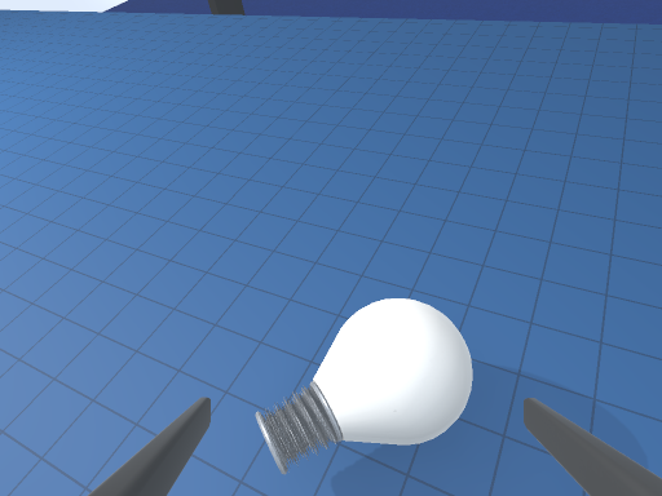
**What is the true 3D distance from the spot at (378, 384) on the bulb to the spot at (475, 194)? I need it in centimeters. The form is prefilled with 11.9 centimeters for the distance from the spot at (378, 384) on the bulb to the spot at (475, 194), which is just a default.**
18.8

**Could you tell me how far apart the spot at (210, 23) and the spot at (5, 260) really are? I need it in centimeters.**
49.1

